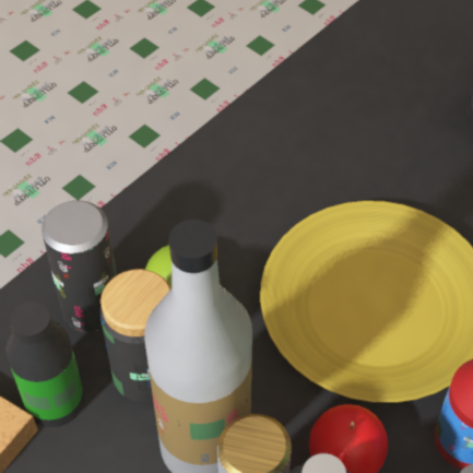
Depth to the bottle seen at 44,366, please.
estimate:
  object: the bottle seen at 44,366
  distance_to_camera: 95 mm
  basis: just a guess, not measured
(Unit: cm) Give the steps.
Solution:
Physical size: about 4.9 cm
Endpoints: (13, 374), (74, 353)
Size in the image = sqrt((74 - 13)^2 + (374 - 353)^2) = 65 px
Focal length: about 1050 px
Depth = focal length * physical size / size in the image = 1050 * 4.9 / 65 = 79.2 cm
